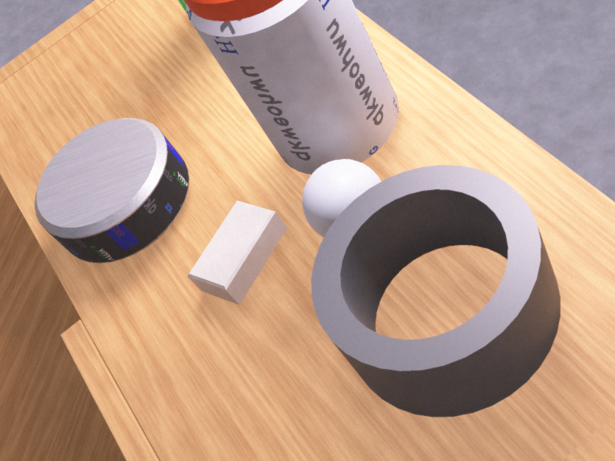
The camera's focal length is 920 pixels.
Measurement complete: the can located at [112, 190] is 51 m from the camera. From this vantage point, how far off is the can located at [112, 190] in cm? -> 51 m can't be right. It looks like about 50.8 cm.
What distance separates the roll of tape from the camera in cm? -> 44.3 cm
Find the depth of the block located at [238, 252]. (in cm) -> 47.4 cm
